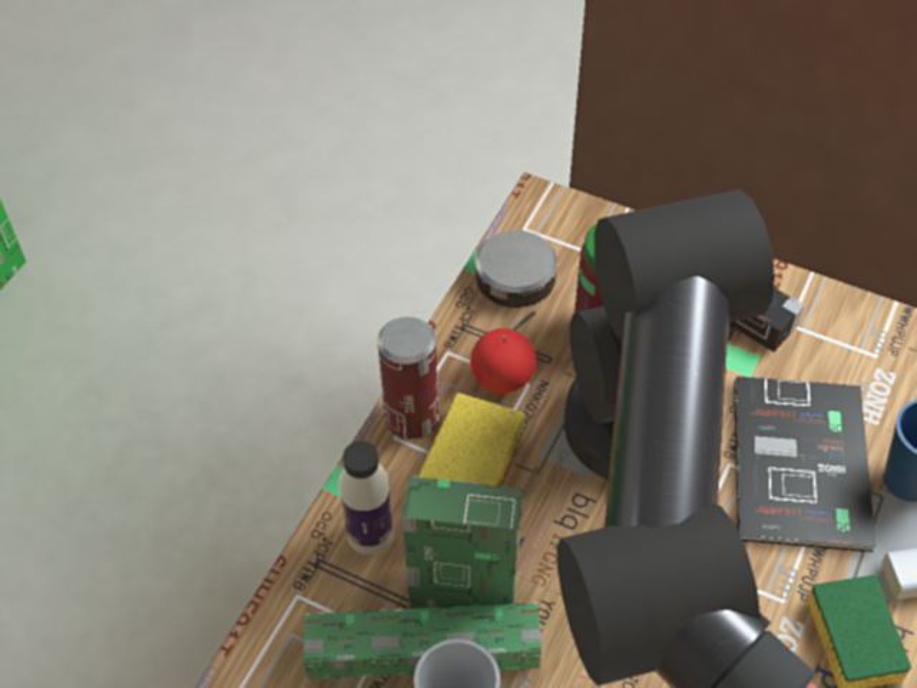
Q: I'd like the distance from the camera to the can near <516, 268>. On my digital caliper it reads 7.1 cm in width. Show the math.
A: Real span = 7.1 cm (your figure)
Edges: (476, 268), (556, 268)
Span in pixels = 556 - 476 = 80 px
Focal length ≈ 1330 px
Distance = focal length * real span / span in pixels = 1330 * 7.1 / 80 = 118.0 cm
